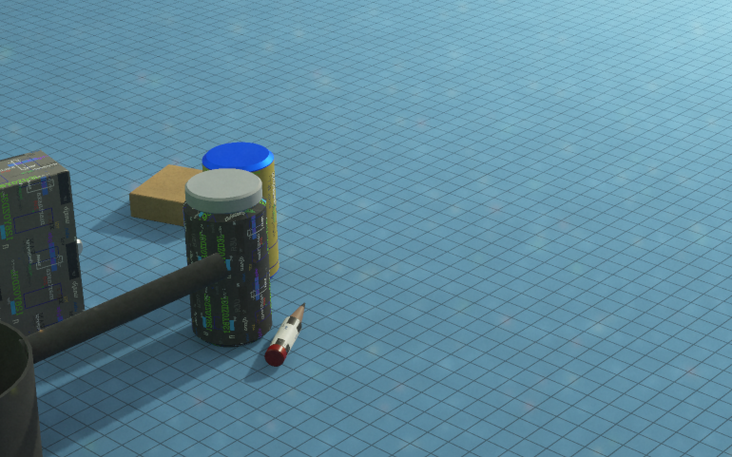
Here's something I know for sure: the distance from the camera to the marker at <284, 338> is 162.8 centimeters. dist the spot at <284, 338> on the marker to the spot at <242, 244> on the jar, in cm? 10.7 centimeters
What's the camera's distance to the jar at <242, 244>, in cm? 160 centimeters
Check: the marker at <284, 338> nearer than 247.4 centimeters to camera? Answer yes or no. Yes
